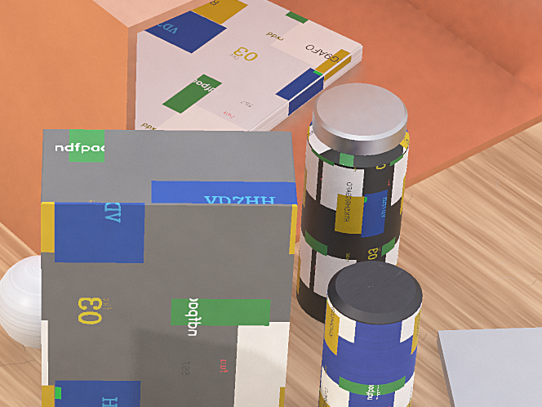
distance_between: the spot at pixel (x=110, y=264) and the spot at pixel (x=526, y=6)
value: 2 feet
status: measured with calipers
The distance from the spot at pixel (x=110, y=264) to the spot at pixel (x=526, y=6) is 2 feet.
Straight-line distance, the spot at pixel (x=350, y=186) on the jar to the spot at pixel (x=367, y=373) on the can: 0.6 feet.
